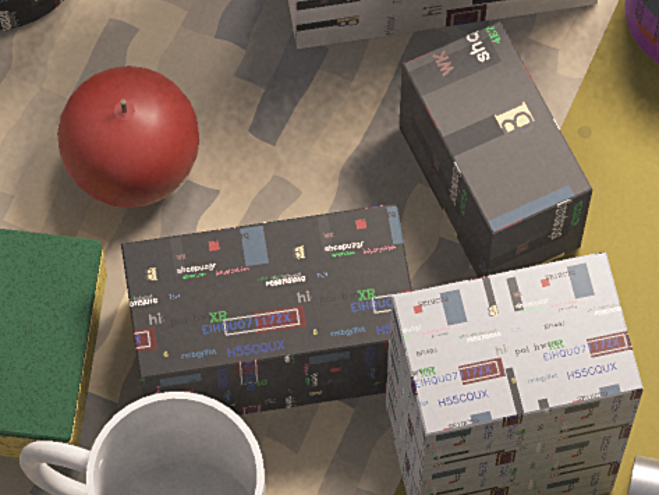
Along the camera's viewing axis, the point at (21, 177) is 4.8 ft out.
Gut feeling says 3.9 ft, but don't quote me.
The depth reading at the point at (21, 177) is 4.8 ft.
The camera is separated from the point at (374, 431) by 4.6 ft.
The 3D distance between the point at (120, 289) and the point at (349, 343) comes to 0.5 ft.
